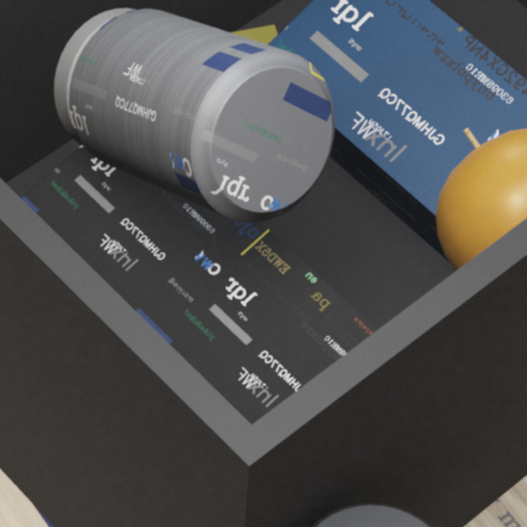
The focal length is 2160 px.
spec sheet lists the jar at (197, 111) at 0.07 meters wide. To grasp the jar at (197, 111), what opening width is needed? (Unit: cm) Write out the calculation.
Actual span = 7.0 cm (as stated)
There's nothing to calculate: the width is 7.0 cm.
